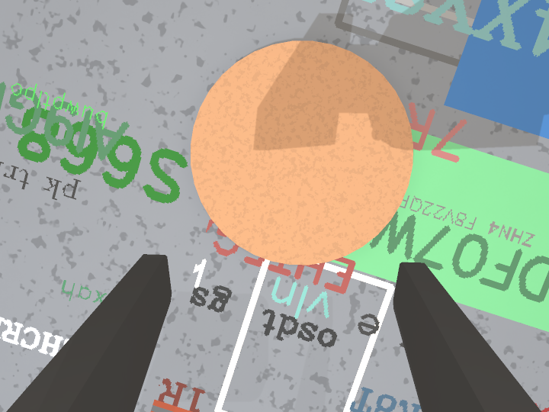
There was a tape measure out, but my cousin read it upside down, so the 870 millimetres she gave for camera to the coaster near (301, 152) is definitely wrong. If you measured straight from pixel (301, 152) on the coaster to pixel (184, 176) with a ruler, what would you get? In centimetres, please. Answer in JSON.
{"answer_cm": 5.8}
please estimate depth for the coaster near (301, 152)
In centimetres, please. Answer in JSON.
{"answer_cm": 19.1}
